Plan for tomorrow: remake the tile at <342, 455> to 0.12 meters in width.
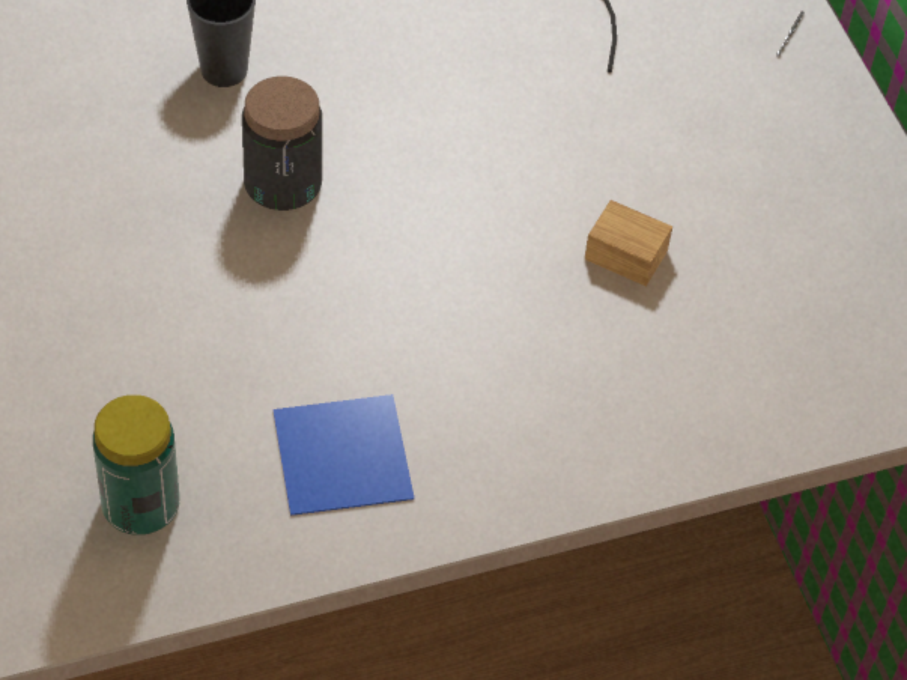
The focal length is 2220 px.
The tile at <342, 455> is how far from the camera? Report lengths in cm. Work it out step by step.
True size ≈ 10.7 cm
Endpoints: (281, 462), (402, 446)
Apparent size = √((402 - 281)² + (462 - 446)²) = 122 px
Distance from the camera = focal length × true size / apparent size = 2220 × 10.7 / 122 = 194.7 cm
